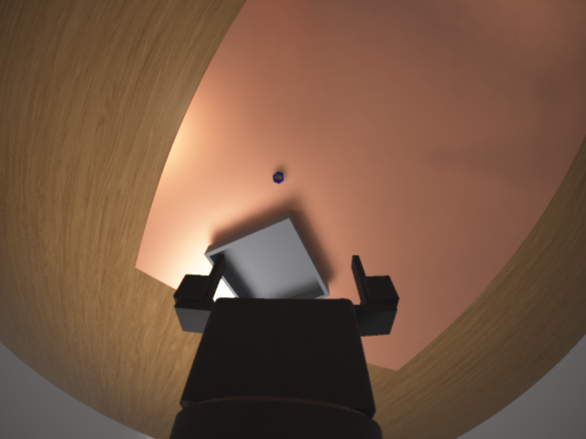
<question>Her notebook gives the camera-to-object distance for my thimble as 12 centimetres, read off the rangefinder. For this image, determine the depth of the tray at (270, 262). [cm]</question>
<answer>Close to 48.8 cm.</answer>
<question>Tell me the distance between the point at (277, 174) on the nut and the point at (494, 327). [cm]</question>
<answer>Just about 218.6 cm.</answer>
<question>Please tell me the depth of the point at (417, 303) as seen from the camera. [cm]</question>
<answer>Around 53.8 cm.</answer>
